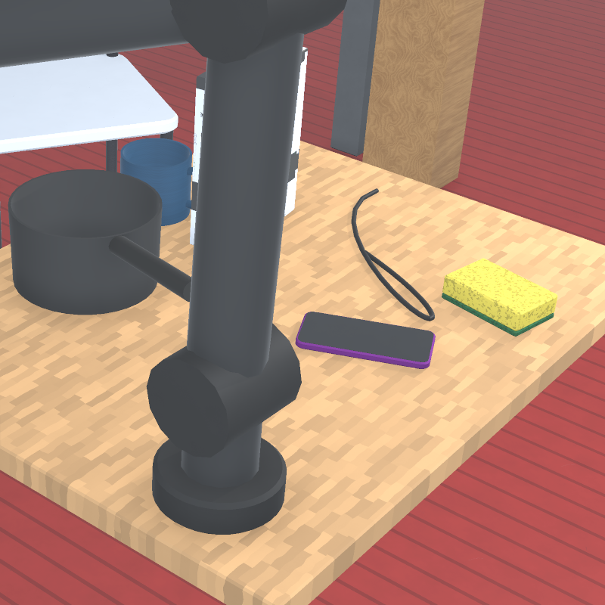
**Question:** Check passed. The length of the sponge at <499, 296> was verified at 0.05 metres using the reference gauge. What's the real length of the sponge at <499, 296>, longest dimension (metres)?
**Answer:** 0.05

